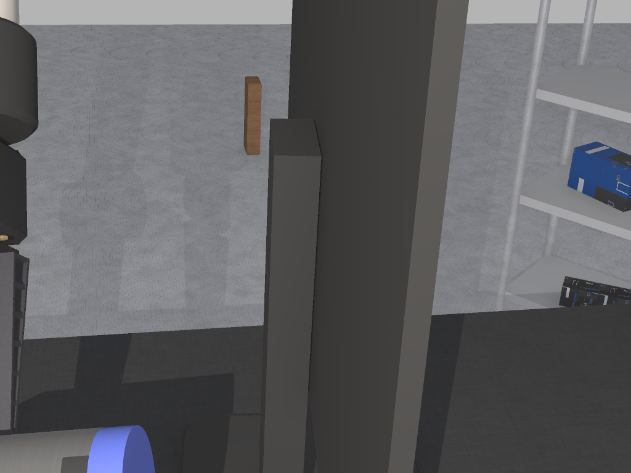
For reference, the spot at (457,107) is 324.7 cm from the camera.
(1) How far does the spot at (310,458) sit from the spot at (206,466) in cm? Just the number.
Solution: 6.1
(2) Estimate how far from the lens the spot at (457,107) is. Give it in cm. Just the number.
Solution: 324.7
